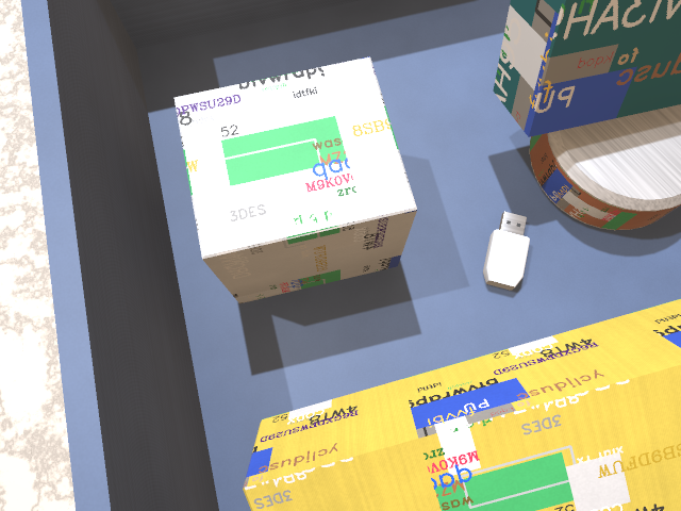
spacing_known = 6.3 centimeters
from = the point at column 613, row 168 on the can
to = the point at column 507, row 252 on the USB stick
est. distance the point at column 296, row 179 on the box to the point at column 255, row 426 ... 12.3 centimeters
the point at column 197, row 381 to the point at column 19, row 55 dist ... 110.9 centimeters
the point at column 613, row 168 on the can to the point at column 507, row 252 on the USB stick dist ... 6.3 centimeters
